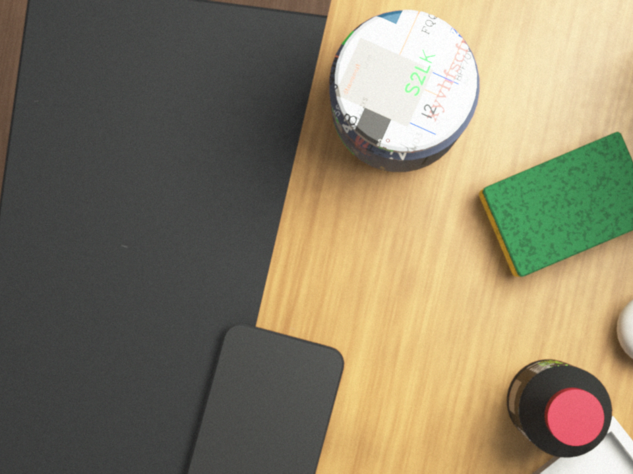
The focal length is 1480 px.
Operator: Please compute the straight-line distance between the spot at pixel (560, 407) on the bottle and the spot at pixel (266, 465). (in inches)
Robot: 7.7
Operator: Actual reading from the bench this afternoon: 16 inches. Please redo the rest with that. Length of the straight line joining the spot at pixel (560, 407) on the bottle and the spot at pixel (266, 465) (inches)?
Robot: 16
